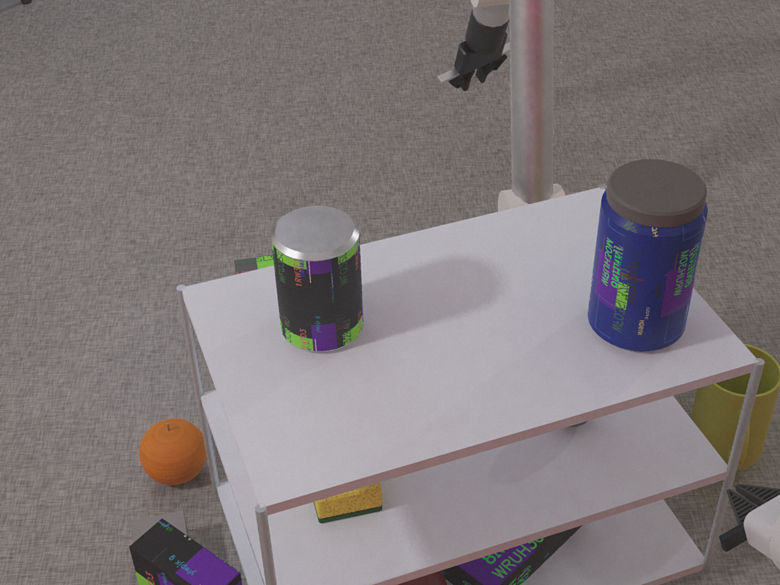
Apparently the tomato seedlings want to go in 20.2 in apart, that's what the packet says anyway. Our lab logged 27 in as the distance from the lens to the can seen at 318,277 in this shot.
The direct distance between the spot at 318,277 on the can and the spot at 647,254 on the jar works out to 7.5 in.
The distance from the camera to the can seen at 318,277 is 27 in.
